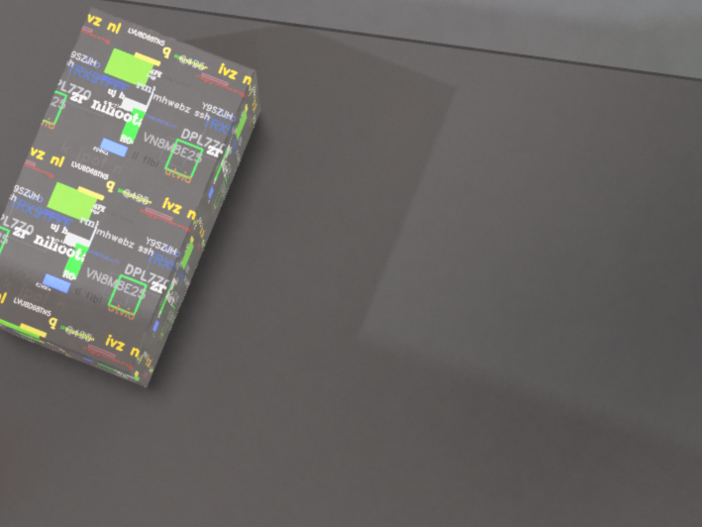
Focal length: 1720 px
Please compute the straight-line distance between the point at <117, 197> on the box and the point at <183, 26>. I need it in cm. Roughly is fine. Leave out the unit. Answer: 11
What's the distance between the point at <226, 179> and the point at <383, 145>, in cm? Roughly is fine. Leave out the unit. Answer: 7
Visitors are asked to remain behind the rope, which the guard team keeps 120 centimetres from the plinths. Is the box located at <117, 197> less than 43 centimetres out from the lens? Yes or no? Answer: no
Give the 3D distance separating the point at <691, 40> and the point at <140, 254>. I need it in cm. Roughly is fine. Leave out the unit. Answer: 83
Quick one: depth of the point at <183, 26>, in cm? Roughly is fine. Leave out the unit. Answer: 74
